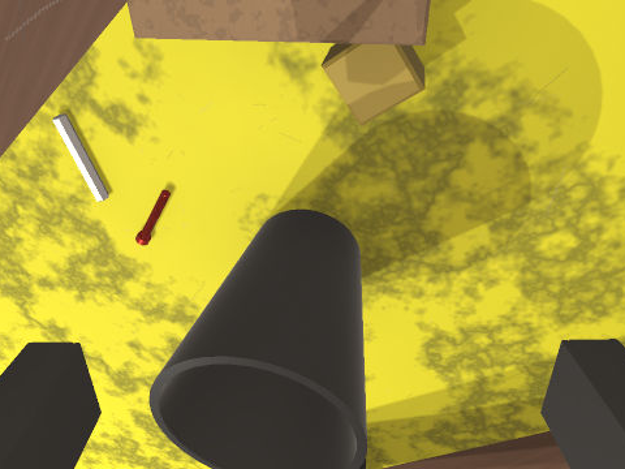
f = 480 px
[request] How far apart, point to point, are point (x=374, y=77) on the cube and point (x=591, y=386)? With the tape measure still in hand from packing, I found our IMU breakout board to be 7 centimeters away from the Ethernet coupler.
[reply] Roughly 9.4 centimeters.
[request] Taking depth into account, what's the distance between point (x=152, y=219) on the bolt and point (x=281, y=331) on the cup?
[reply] 10 centimeters
